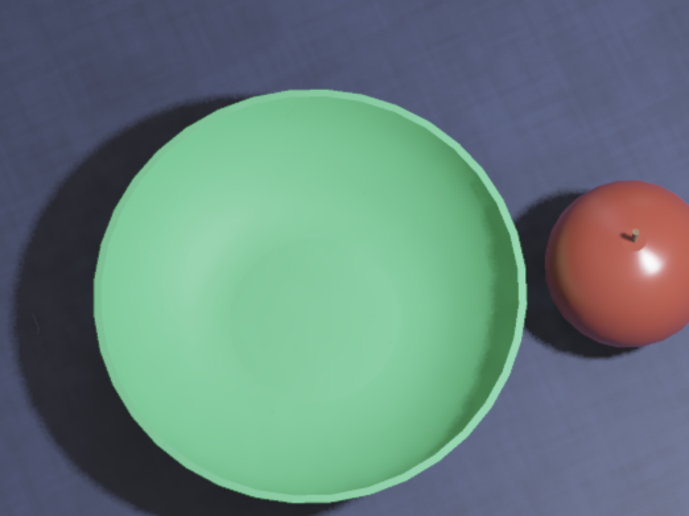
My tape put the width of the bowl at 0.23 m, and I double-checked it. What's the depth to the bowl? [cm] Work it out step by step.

True size: about 23.0 cm (given)
Opposite edges: (95, 296), (525, 296)
Size in the image = 525 - 95 = 430 px
Focal length: about 2750 px
Distance = focal length * true size / size in the image = 2750 * 23.0 / 430 = 147.1 cm
